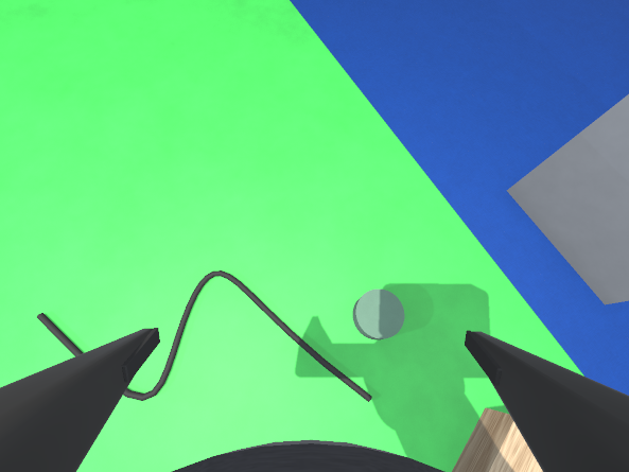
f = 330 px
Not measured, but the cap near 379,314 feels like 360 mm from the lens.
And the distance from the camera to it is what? The cap near 379,314 is at a depth of 319 mm.
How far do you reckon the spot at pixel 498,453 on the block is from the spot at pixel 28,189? The direct distance between the spot at pixel 498,453 on the block and the spot at pixel 28,189 works out to 530 mm.
